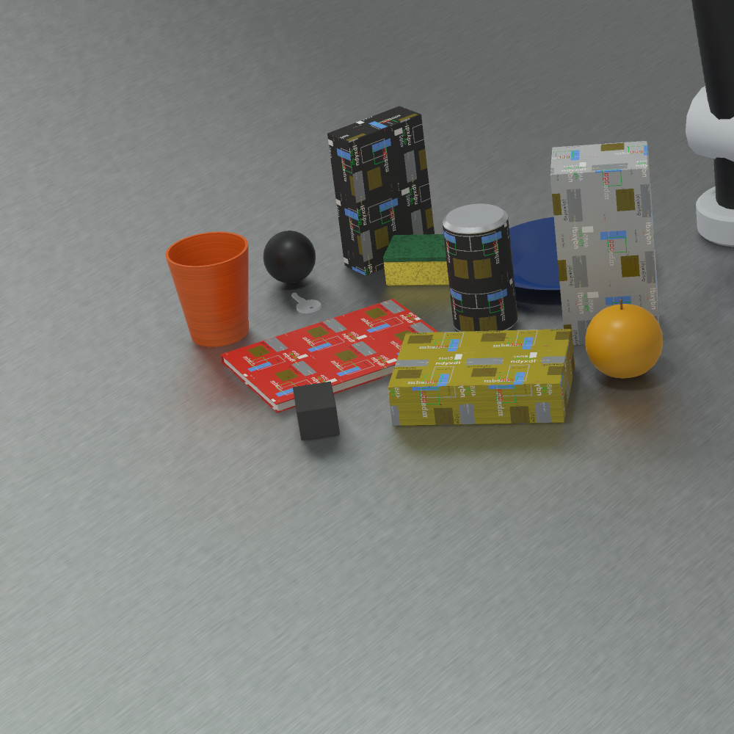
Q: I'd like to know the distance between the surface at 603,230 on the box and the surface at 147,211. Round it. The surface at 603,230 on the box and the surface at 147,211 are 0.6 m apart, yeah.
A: 0.6 m.
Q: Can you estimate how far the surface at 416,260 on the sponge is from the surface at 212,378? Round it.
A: 0.2 m.
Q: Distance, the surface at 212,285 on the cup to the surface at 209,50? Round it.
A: 0.8 m.
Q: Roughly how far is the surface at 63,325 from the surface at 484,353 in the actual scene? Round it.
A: 0.4 m.
